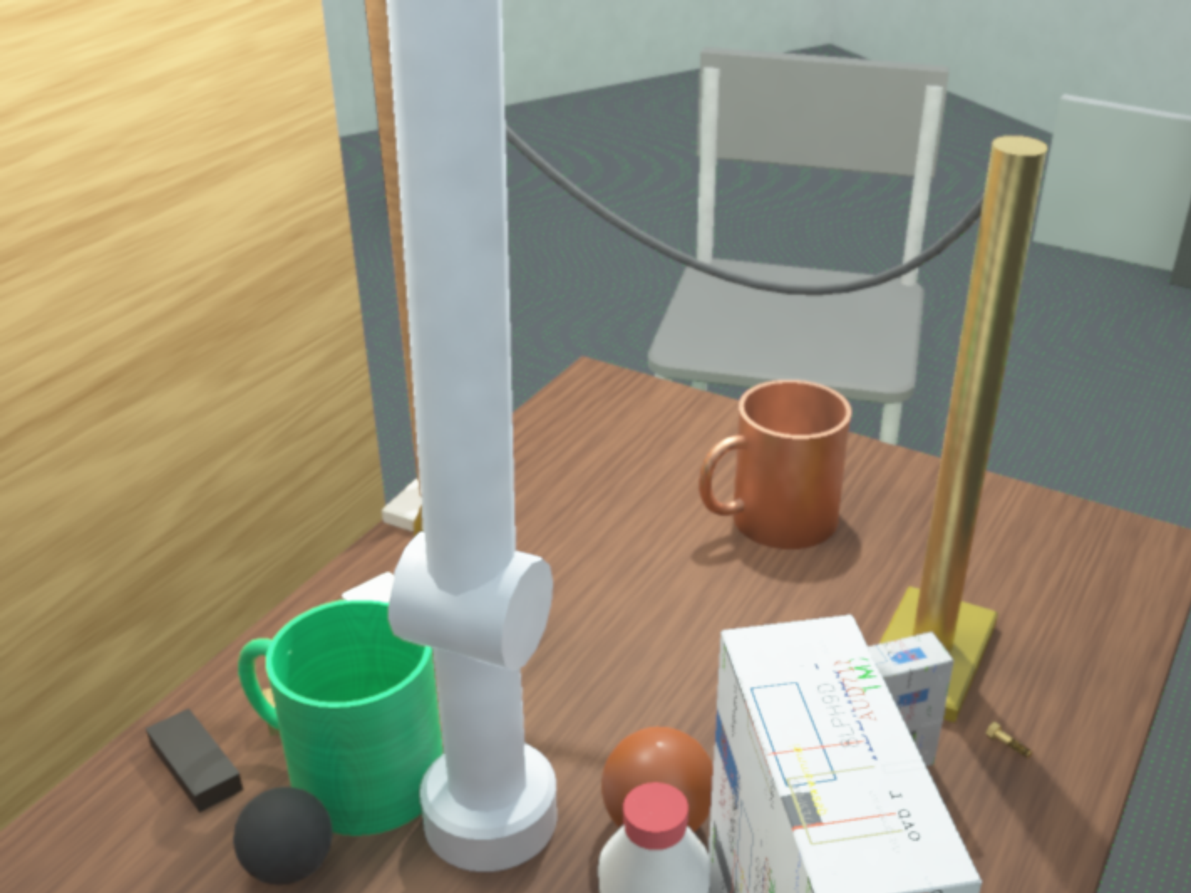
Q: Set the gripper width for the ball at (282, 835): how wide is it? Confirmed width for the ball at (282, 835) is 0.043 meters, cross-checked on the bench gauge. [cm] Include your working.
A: Physical span ≈ 4.3 cm (as stated)
No estimate is needed, so the answer is 4.3 cm.
